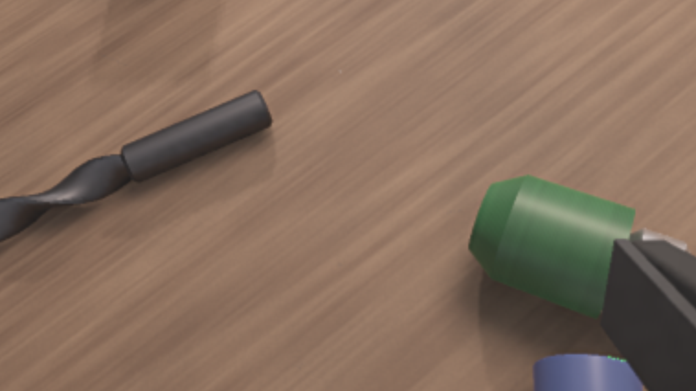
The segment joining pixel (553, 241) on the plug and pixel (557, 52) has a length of 76 millimetres.
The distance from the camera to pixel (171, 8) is 234 millimetres.
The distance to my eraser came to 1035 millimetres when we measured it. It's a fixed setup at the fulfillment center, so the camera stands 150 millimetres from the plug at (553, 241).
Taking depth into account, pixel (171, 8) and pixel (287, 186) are 81 millimetres apart.
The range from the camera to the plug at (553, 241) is 150 millimetres.
